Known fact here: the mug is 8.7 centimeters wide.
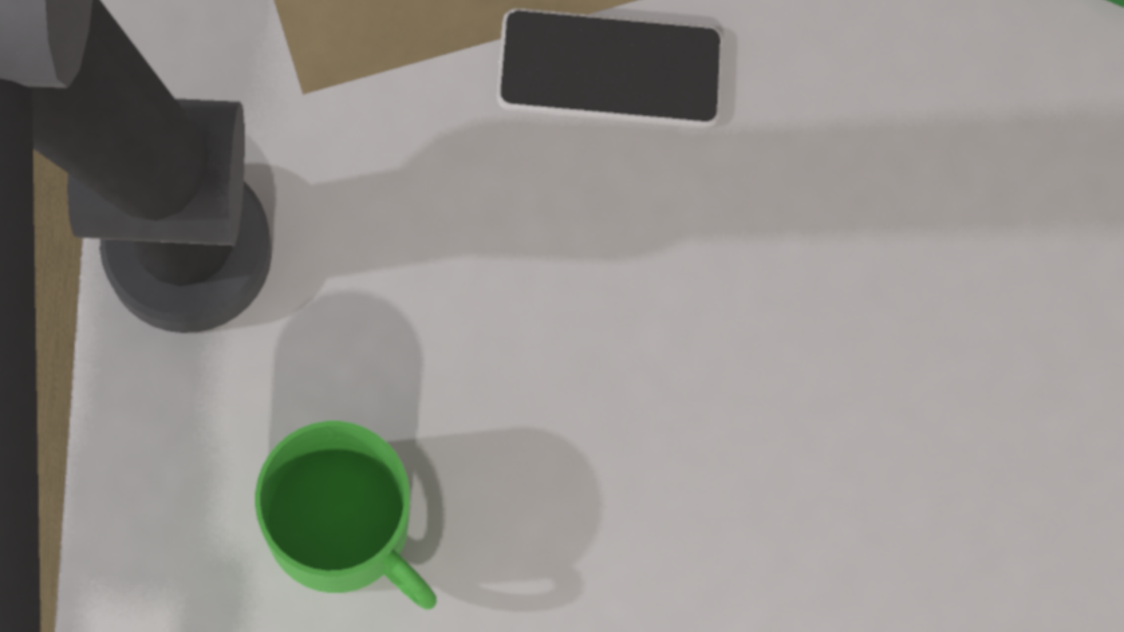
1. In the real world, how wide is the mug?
8.7 centimeters
